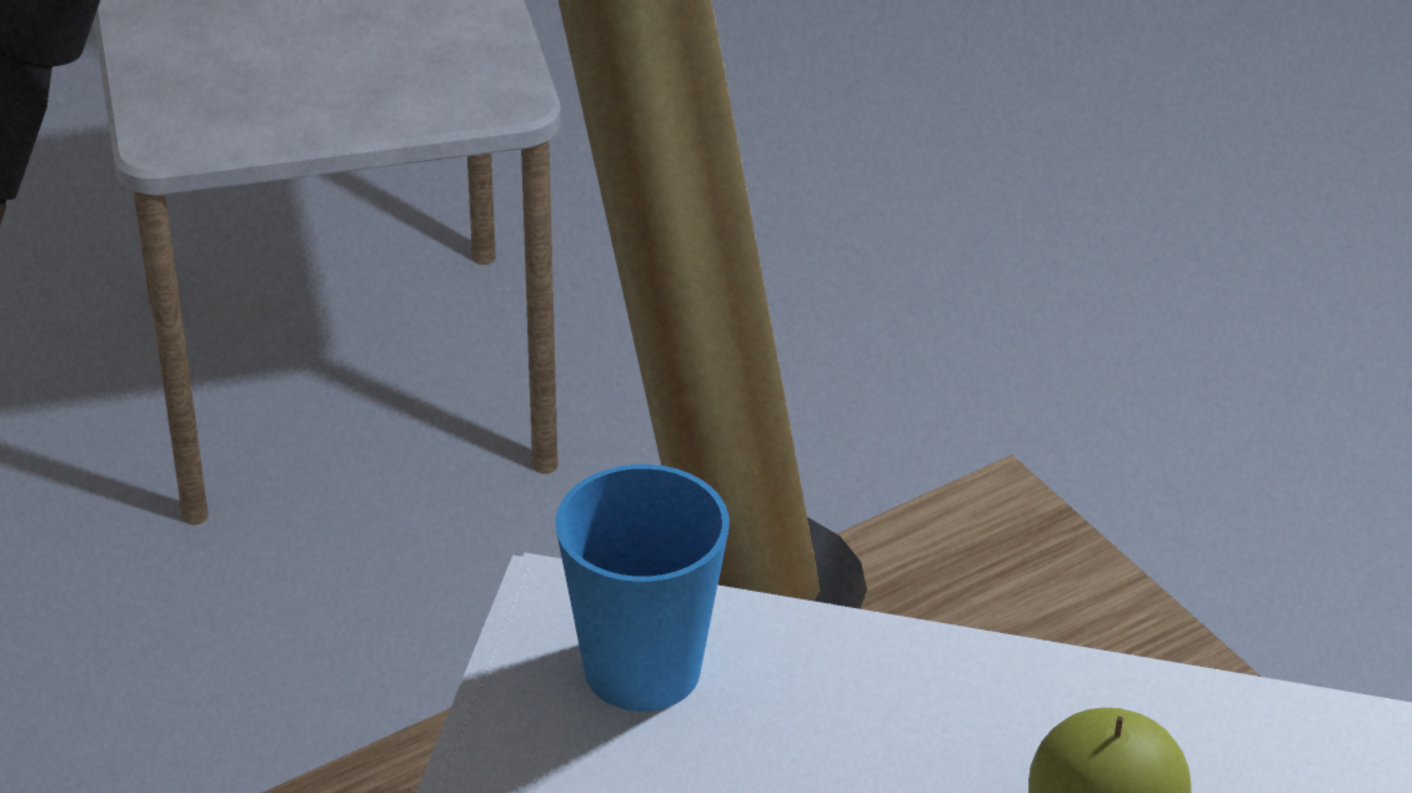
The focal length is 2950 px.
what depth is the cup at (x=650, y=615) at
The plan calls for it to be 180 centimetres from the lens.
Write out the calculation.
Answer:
Physical size ≈ 6.5 cm
Endpoints: (570, 601), (718, 572)
Apparent size = sqrt((718 - 570)^2 + (601 - 572)^2) = 151 px
Distance from the camera = focal length * physical size / apparent size = 2950 * 6.5 / 151 = 127.0 cm
